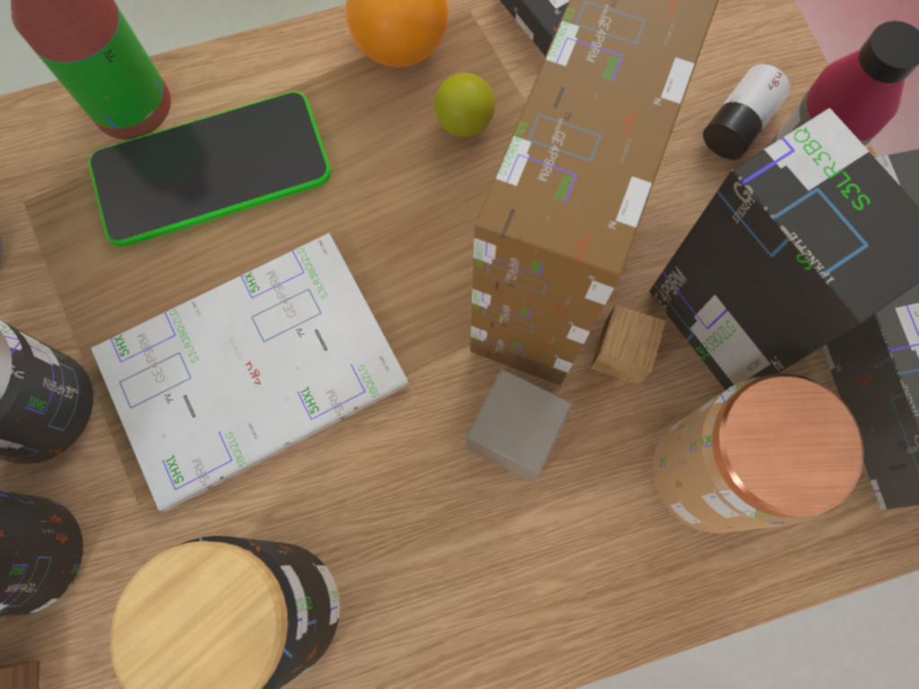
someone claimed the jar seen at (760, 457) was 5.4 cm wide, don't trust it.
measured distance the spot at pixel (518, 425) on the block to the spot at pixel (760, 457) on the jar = 13.8 cm.
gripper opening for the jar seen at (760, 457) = 7.2 cm.
